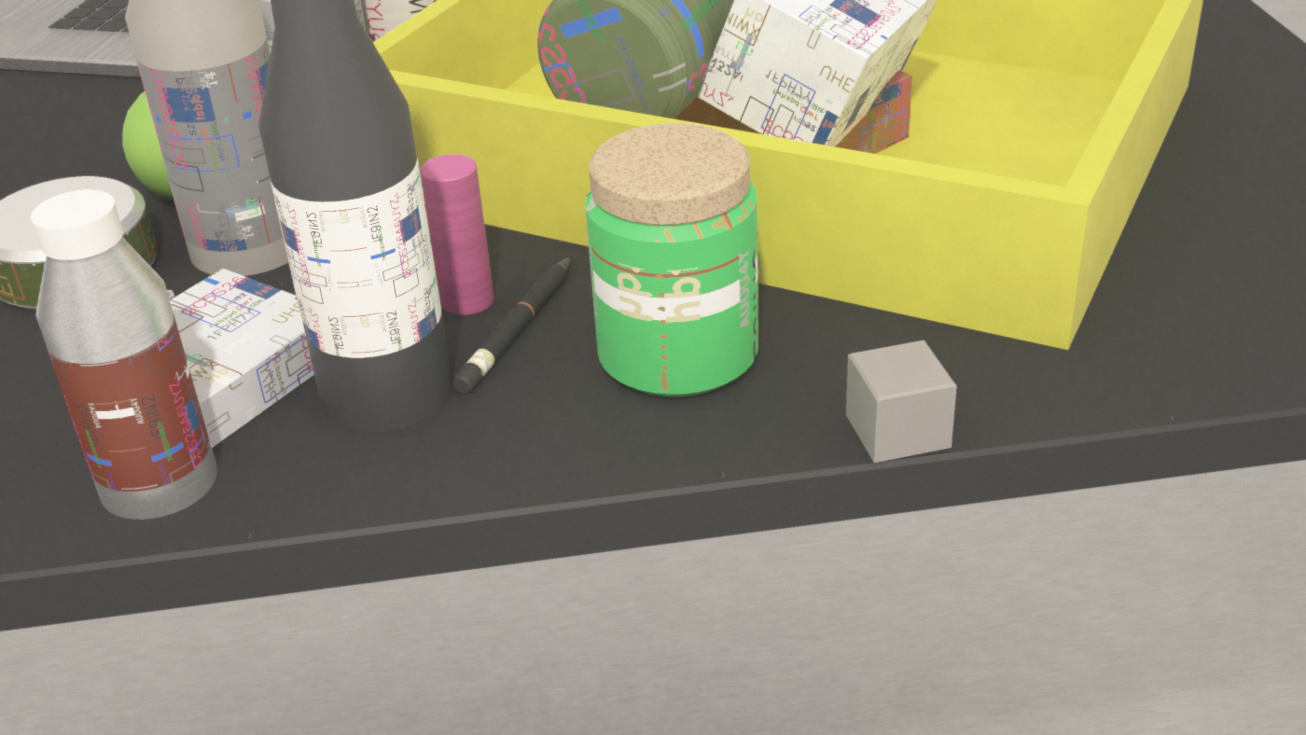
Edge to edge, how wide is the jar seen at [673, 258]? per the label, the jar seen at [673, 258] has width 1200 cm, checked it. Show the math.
1200 cm can't be right, so I'll go by the picture.
Distance ~ 63.2 cm
Endpoints: (589, 261), (756, 259)
Size in the image = sqrt((756 - 589)**2 + (261 - 259)**2) = 167 px
Focal length ~ 1470 px
Real size = distance * size in the image / focal length = 63.2 * 167 / 1470 = 7.2 cm
